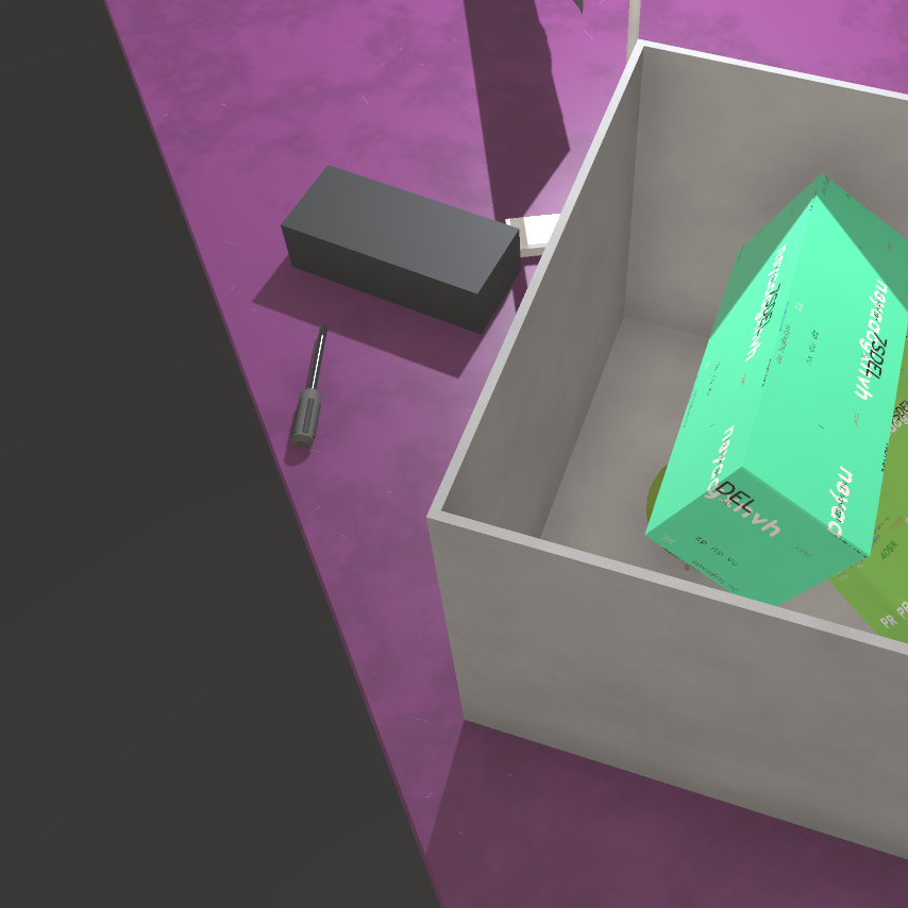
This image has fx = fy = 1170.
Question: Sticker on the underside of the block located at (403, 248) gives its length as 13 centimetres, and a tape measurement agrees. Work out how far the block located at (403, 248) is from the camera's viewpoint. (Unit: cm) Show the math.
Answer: Actual size ≈ 13.0 cm (from the question)
Opposite edges: (294, 208), (511, 285)
Size in the image = sqrt((511 - 294)^2 + (285 - 208)^2) = 230 px
Distance = focal length * actual size / size in the image = 1170 * 13.0 / 230 = 66.1 cm
